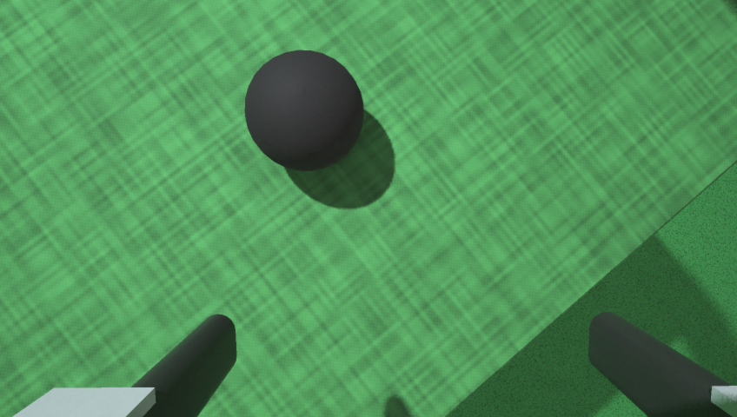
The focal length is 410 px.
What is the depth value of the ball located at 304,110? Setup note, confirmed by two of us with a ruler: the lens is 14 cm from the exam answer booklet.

20 cm

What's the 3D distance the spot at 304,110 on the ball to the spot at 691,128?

26 cm

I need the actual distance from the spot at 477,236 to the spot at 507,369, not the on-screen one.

98 cm

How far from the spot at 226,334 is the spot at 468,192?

19 cm

